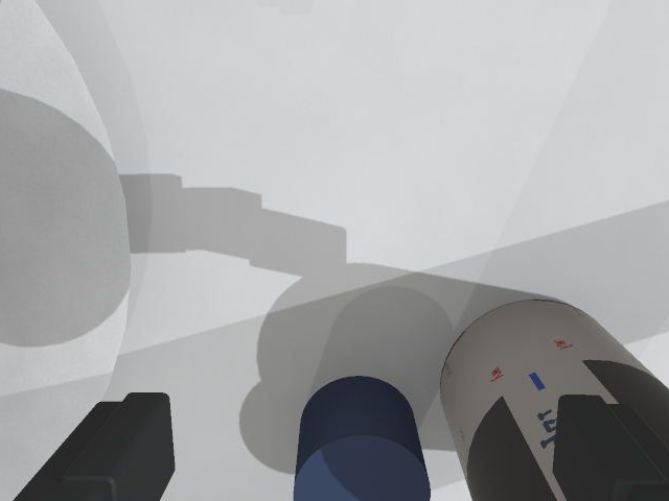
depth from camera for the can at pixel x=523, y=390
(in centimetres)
16.9 centimeters
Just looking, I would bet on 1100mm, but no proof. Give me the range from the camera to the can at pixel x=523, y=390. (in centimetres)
16.9 centimeters
